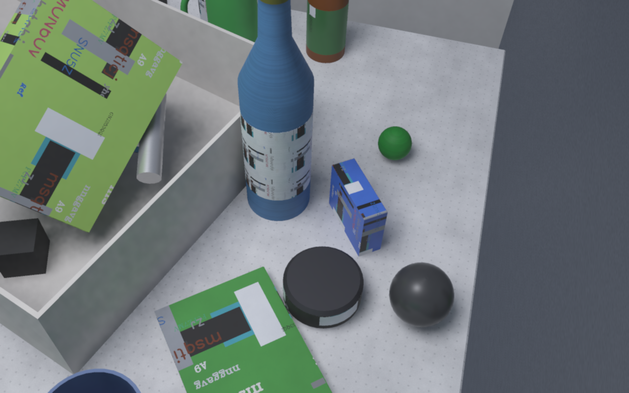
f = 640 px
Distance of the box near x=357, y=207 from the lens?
68.7 centimeters

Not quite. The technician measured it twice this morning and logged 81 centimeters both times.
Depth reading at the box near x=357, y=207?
81 centimeters

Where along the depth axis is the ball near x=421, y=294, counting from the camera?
74.9 centimeters

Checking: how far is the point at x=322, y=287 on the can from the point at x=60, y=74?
39.7 centimeters

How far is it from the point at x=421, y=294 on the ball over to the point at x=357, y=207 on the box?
13.8 centimeters

